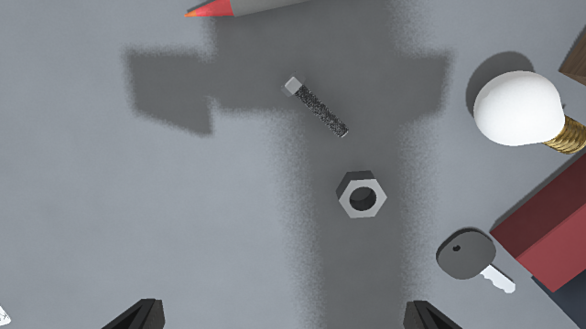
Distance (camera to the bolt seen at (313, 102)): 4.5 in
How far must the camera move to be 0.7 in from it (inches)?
3.8 in
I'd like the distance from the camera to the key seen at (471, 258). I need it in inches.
5.6 in
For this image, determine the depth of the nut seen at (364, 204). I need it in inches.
5.1 in
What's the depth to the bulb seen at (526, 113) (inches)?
4 in
